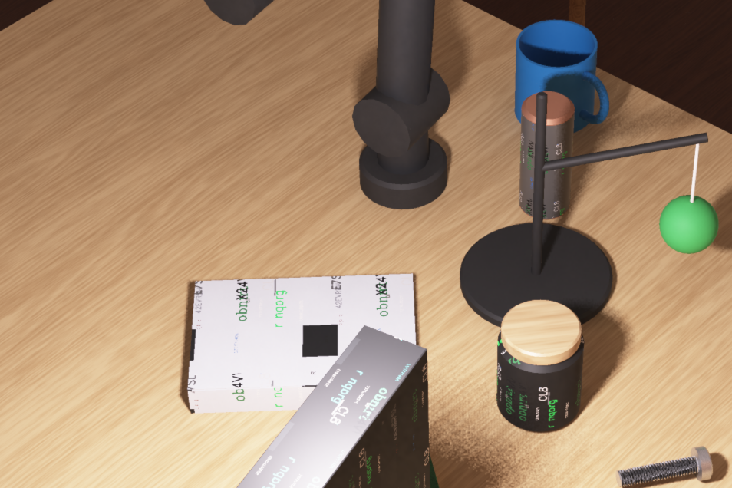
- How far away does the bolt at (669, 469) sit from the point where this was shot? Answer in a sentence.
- Its depth is about 1.75 meters.
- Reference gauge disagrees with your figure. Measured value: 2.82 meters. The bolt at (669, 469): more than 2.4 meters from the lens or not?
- yes
